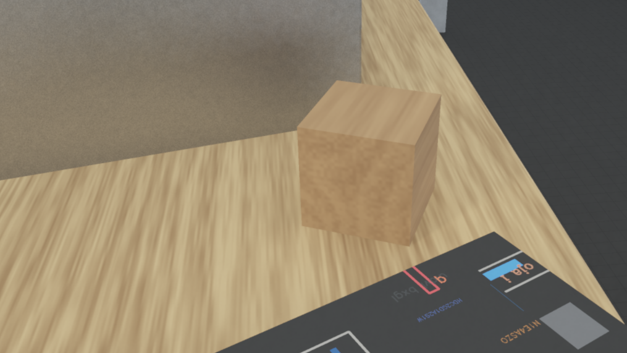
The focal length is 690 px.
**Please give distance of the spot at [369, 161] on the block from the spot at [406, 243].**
0.034 m.

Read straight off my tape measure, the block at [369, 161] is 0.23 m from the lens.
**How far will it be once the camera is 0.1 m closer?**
0.13 m.

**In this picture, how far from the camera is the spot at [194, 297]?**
0.223 m.

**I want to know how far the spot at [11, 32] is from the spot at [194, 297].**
0.123 m.

